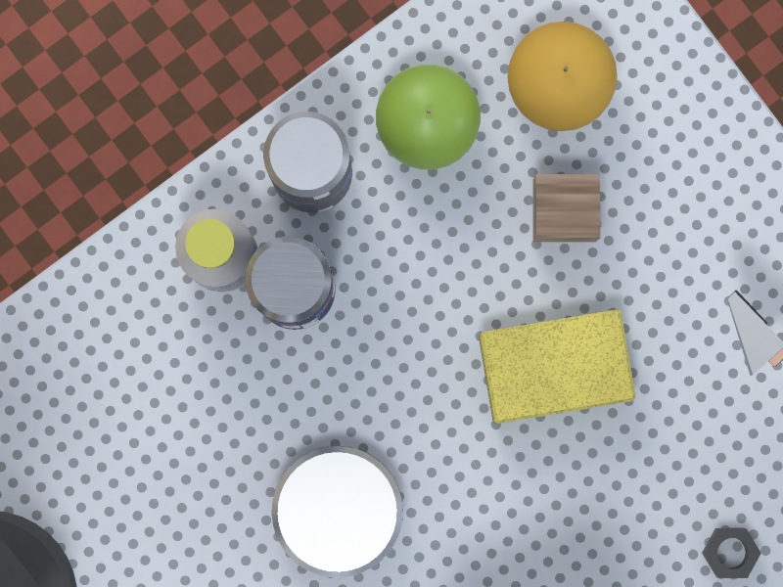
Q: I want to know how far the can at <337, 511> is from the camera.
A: roughly 1.81 m
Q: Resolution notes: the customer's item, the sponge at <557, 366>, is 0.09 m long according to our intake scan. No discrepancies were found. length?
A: 0.09 m
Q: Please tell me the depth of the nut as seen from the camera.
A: roughly 1.76 m
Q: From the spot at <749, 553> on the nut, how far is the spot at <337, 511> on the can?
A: roughly 0.26 m
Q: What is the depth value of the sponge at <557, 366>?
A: roughly 1.75 m
